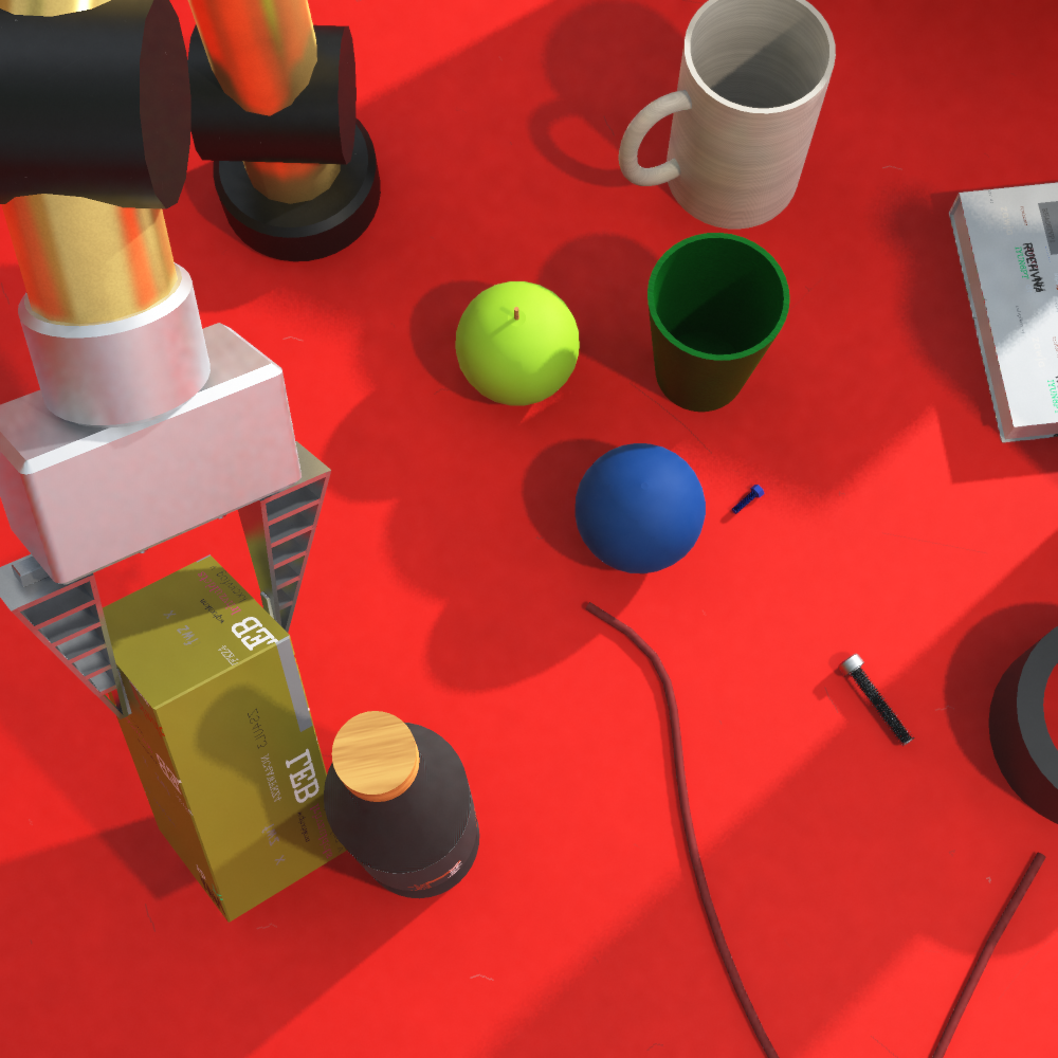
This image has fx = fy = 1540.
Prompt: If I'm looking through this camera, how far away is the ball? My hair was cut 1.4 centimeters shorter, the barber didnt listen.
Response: Estimated at 75.3 centimeters.

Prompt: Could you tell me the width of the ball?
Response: My estimate is 6.4 centimeters.

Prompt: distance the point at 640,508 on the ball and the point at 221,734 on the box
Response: They're about 23.5 centimeters apart.

